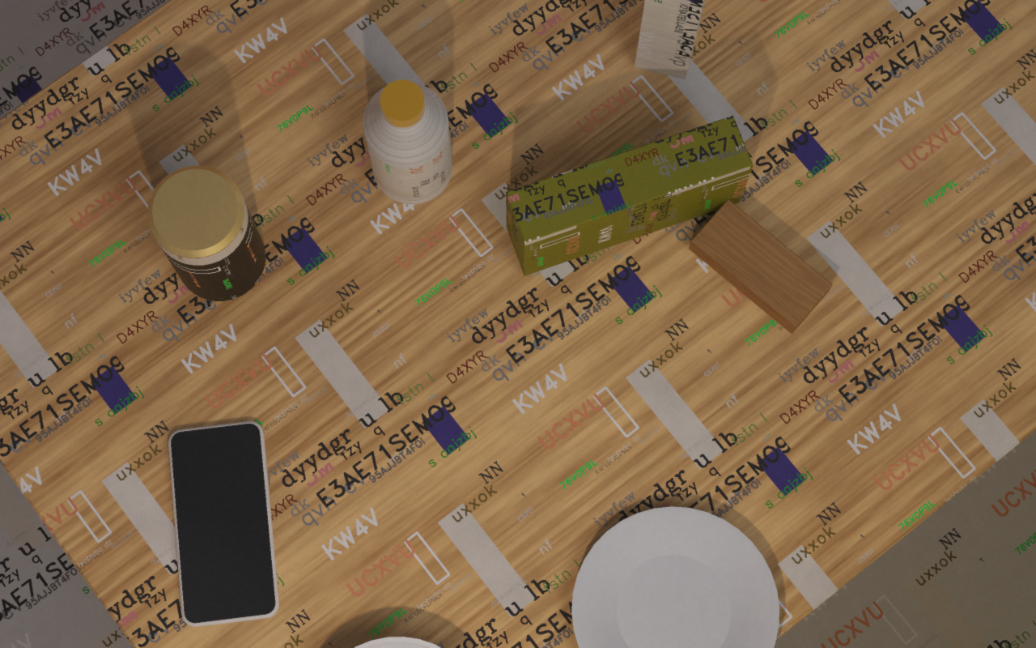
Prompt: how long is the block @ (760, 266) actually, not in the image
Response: Roughly 0.1 m.

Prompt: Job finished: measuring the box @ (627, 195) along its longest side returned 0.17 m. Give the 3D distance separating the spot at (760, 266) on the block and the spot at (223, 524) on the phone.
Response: Roughly 0.41 m.

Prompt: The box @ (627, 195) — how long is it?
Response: 0.17 m.

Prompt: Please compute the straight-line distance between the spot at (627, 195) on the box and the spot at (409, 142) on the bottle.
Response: Roughly 0.15 m.

